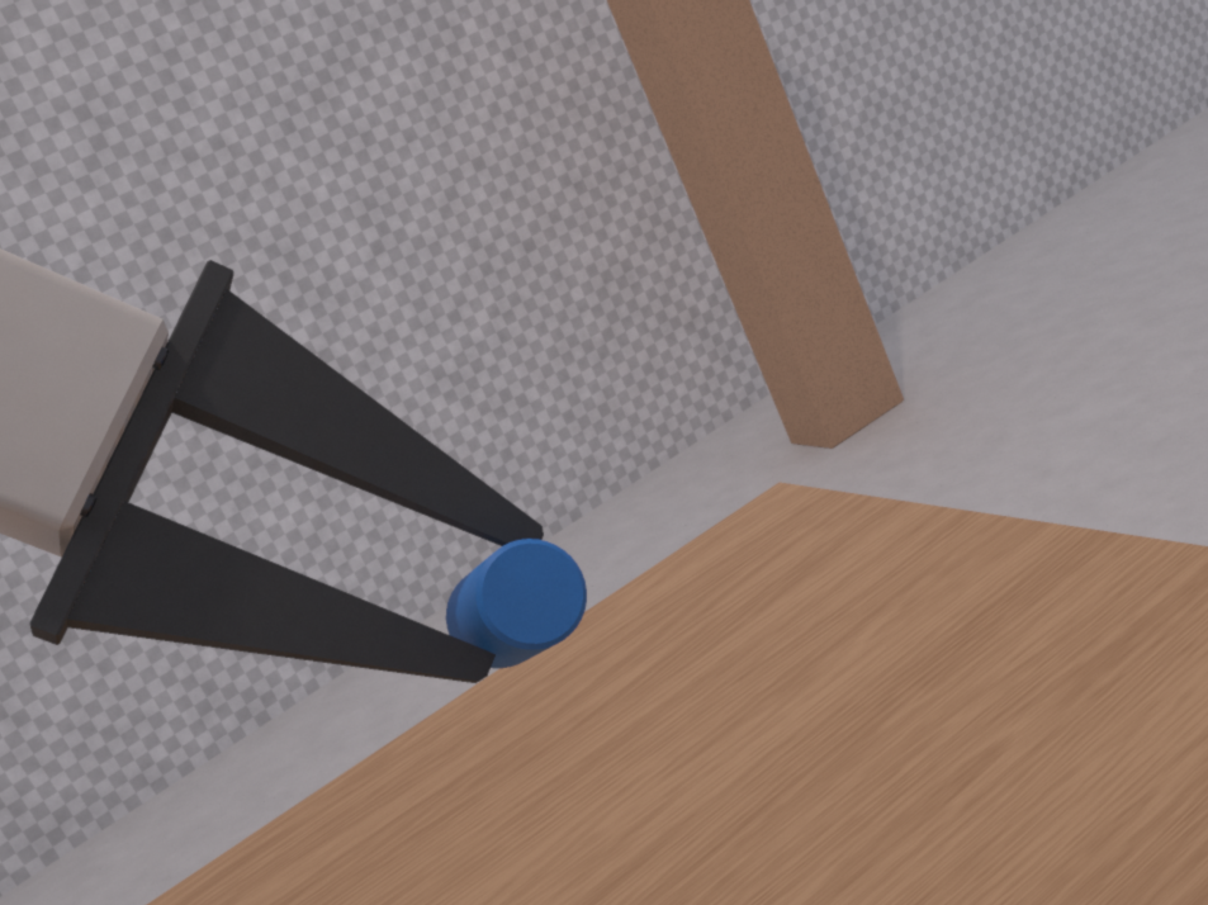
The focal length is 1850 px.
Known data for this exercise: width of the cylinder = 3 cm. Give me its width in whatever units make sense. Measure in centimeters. 3
